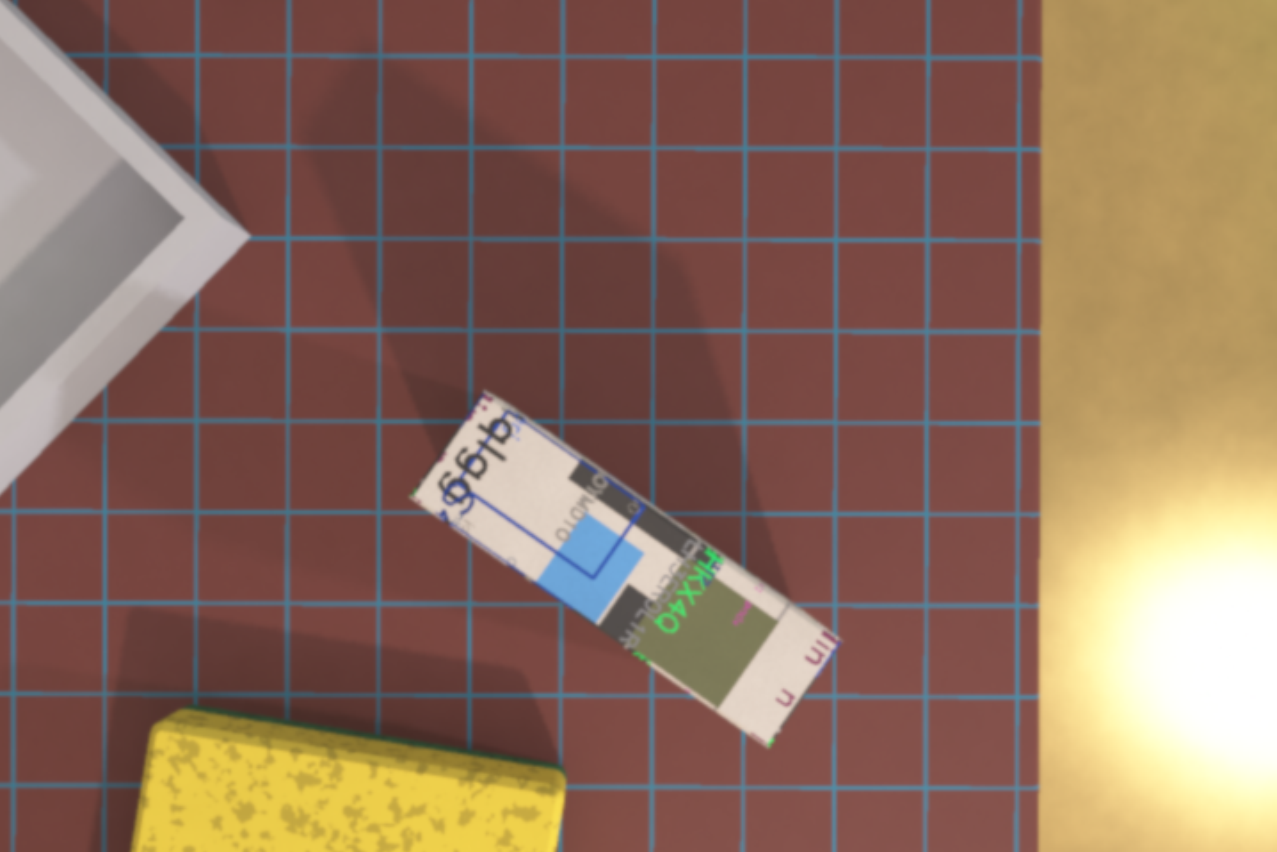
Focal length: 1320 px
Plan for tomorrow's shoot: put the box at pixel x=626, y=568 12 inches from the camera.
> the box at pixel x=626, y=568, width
About 1.1 inches
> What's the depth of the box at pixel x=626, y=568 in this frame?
About 10.8 inches
